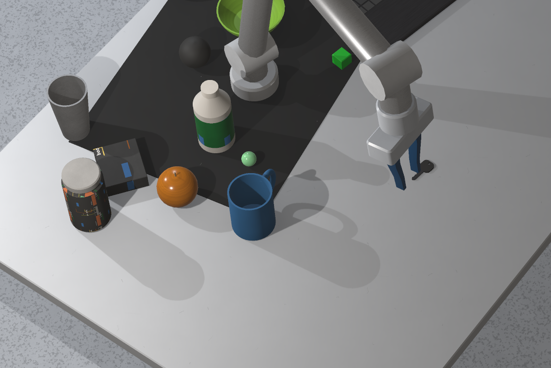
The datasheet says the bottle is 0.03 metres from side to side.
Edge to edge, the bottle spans 0.03 metres.
